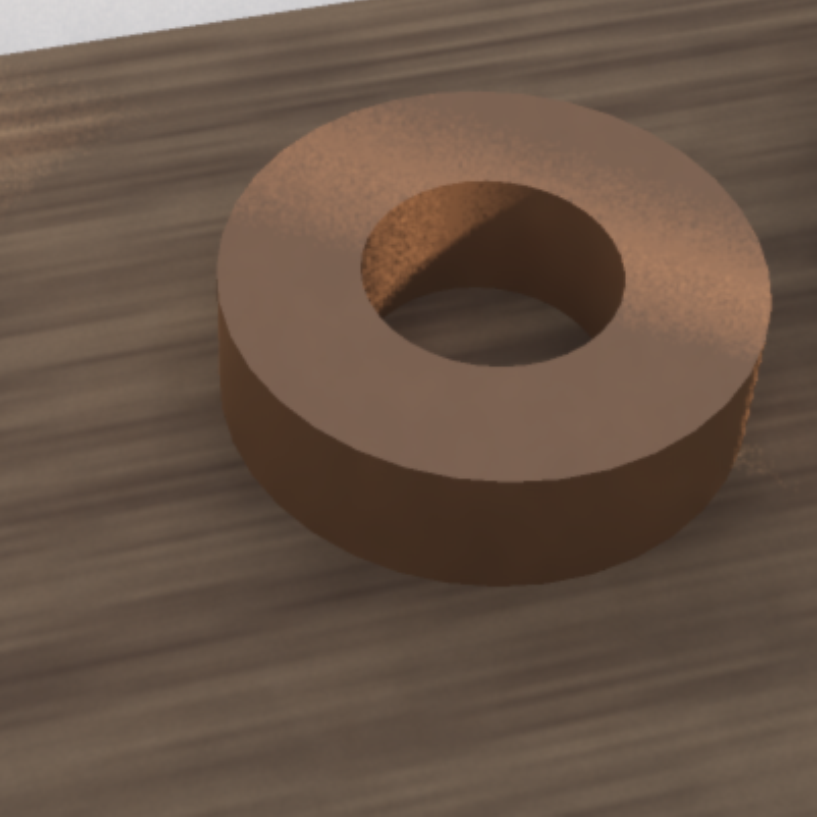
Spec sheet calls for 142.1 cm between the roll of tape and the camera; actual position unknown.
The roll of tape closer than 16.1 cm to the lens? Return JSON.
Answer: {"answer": false}
